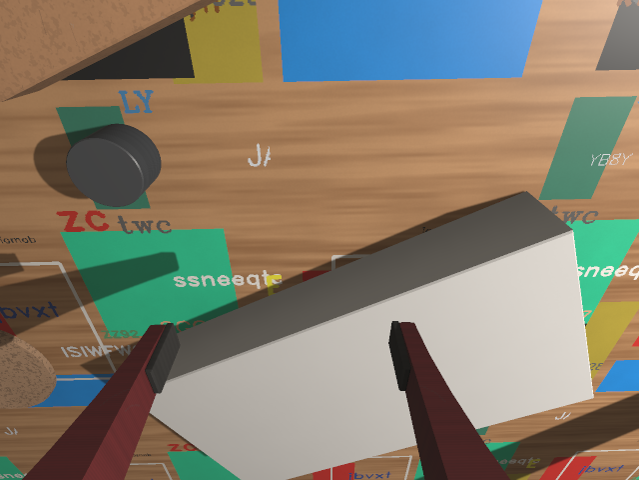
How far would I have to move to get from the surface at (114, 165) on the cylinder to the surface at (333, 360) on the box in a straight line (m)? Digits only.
0.136
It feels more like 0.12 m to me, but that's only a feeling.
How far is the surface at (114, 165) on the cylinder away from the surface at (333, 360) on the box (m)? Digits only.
0.136
